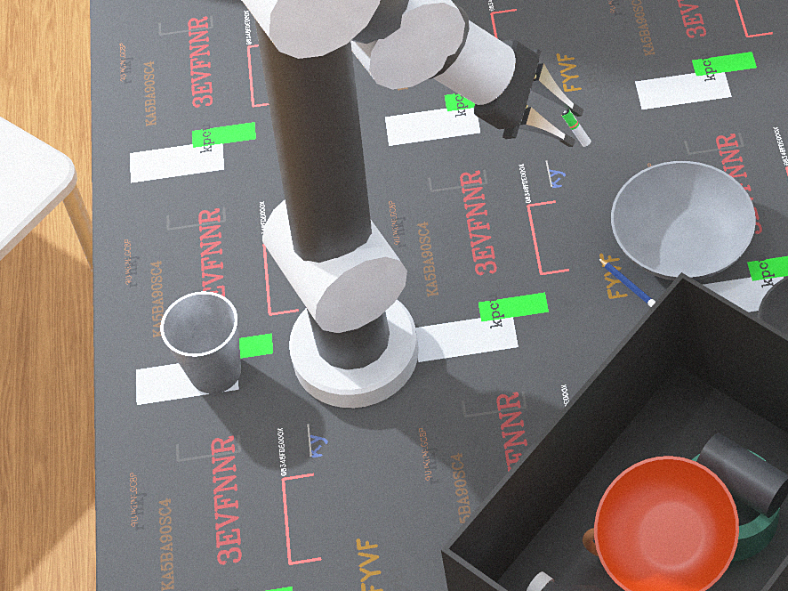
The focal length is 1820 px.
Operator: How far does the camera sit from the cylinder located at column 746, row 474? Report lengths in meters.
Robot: 1.77 meters.
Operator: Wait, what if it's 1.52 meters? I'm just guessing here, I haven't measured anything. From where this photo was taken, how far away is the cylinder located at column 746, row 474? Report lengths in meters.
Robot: I'd say 1.77 meters.
